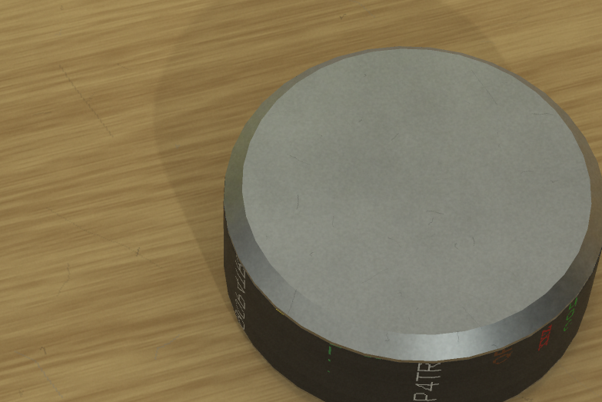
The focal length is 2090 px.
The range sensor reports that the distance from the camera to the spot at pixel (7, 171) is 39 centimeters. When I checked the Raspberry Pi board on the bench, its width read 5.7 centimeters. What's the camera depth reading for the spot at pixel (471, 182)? about 35.8 centimeters
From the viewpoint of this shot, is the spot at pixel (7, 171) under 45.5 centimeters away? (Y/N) Y
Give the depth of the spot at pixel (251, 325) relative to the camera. about 36.1 centimeters
